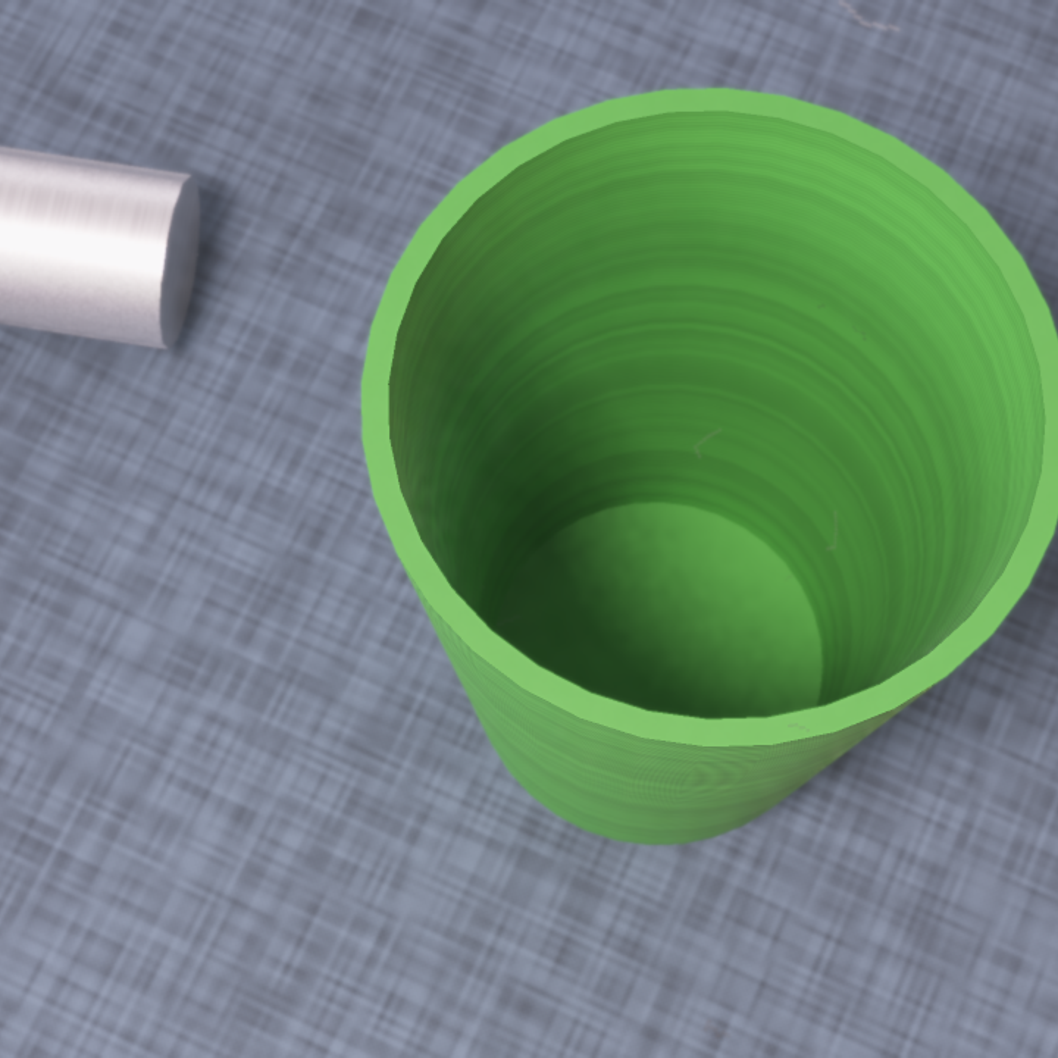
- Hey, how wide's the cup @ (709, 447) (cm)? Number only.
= 7.9
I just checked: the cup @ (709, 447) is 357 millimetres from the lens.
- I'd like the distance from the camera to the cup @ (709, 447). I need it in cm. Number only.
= 35.7
